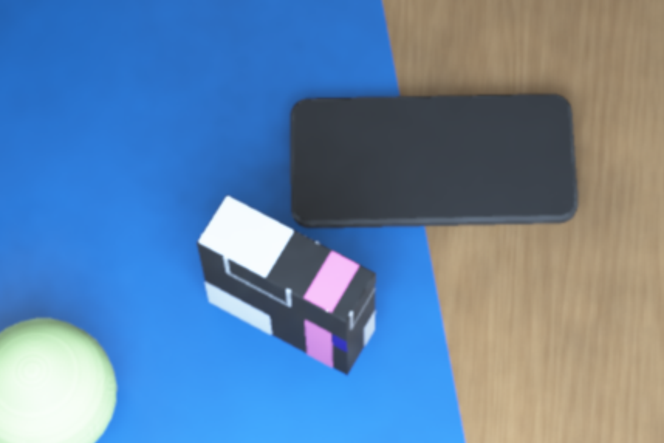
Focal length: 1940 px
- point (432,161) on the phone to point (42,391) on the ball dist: 9 inches
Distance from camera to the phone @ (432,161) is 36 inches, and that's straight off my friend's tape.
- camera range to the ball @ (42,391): 32.3 inches
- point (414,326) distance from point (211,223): 4.7 inches
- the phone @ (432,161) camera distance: 36 inches
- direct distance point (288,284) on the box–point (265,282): 0.4 inches
